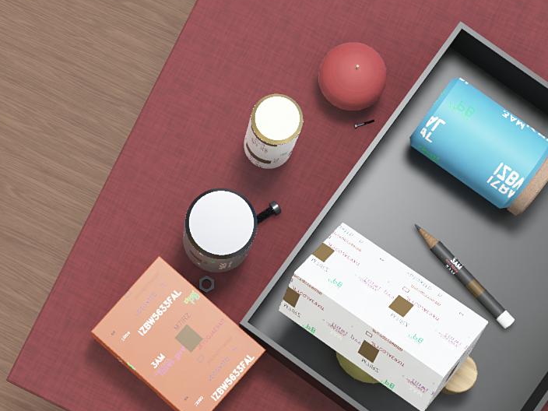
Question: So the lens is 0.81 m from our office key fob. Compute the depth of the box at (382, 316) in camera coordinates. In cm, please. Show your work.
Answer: Actual size ≈ 11.1 cm
Edges: (348, 360), (412, 270)
Apparent size = sqrt((412 - 348)^2 + (360 - 270)^2) = 110 px
Focal length ≈ 1630 px
Distance = focal length * actual size / apparent size = 1630 * 11.1 / 110 = 164.5 cm
